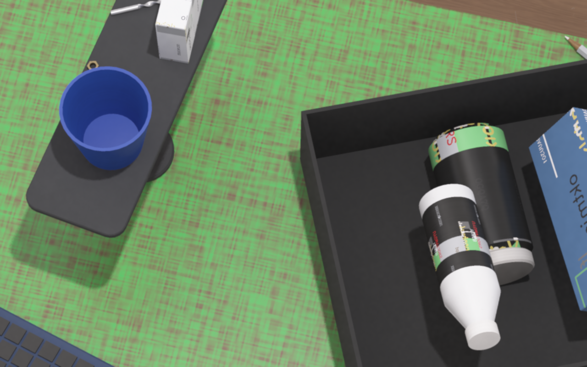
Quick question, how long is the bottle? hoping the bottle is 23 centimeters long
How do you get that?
Distance ≈ 187.4 cm
Opposite edges: (442, 186), (486, 349)
Apparent size = √((486 − 442)² + (349 − 186)²) = 169 px
Focal length ≈ 2010 px
True size = distance × apparent size ÷ focal length = 187.4 × 169 ÷ 2010 = 15.8 cm
